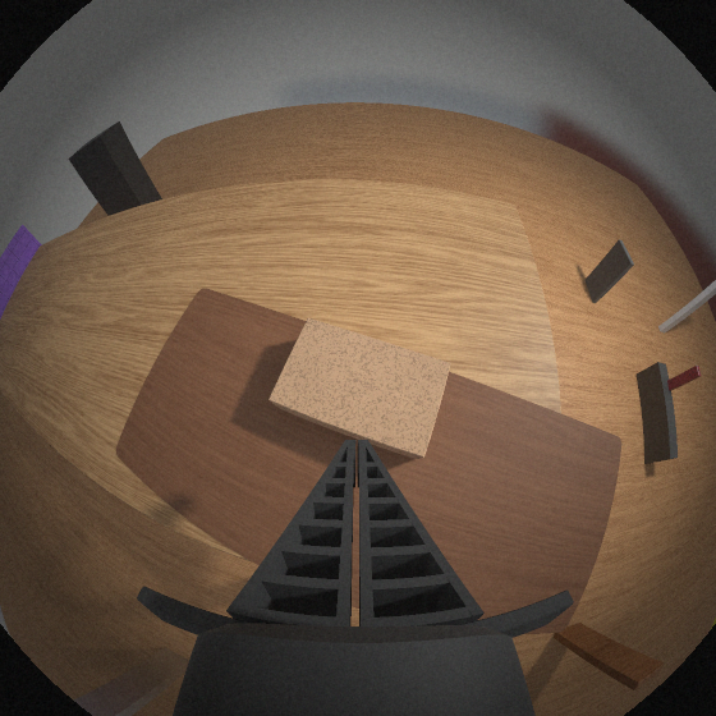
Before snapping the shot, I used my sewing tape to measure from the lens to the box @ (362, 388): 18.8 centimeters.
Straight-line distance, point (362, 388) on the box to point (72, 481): 172 centimeters.
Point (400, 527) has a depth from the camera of 6.3 centimeters.
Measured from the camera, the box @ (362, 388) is 18.8 centimeters away.
